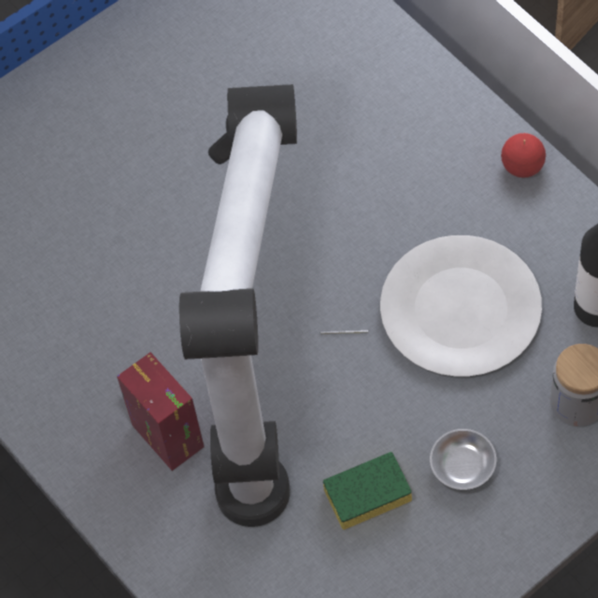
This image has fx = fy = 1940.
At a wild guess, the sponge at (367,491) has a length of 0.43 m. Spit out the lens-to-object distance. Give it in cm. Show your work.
Real span ≈ 11.4 cm
Edges: (331, 505), (402, 475)
Span in the image = √((402 − 331)² + (505 − 475)²) = 77 px
Depth = focal length × real span ÷ span in the image = 1940 × 11.4 ÷ 77 = 287.2 cm
